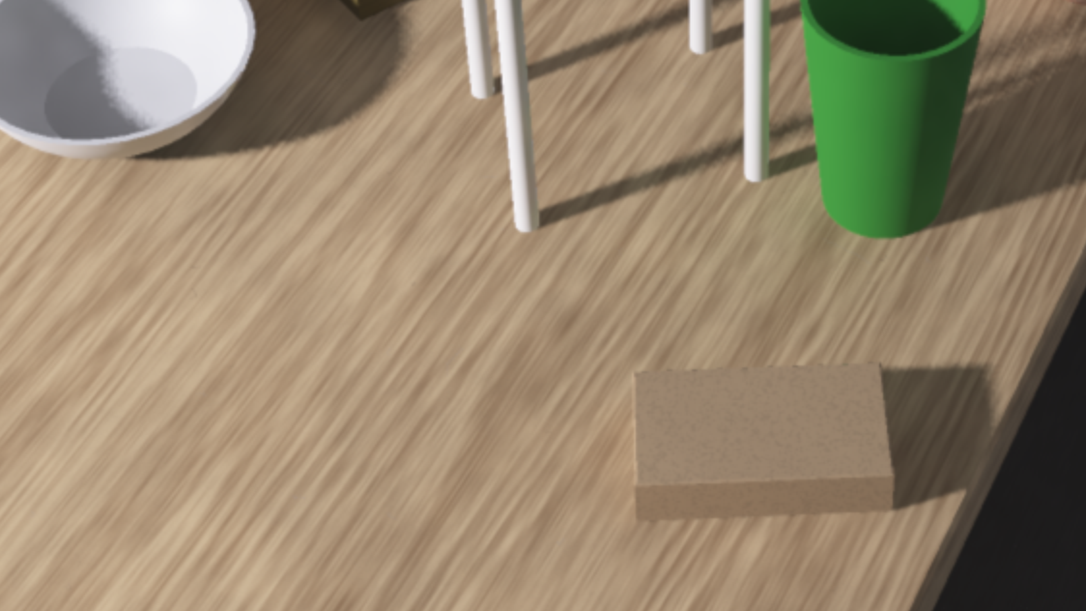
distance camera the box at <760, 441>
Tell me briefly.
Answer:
Maybe 92.5 cm.
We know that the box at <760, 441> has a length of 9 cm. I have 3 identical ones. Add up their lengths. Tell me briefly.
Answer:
That would be 27 cm.
